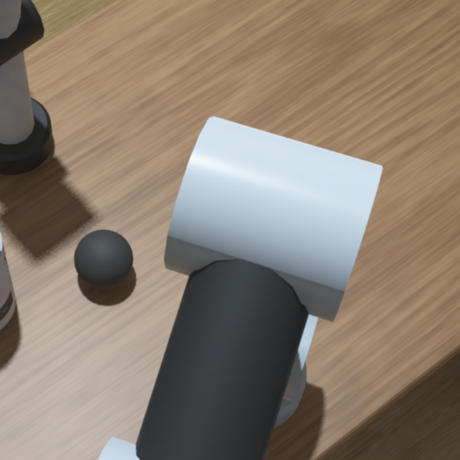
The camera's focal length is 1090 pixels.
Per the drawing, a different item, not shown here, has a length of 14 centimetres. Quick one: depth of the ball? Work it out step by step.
Actual size: about 5.5 cm
Edges: (74, 259), (133, 259)
Size in pixels = 133 - 74 = 59 px
Depth = focal length * actual size / size in pixels = 1090 * 5.5 / 59 = 101.6 cm
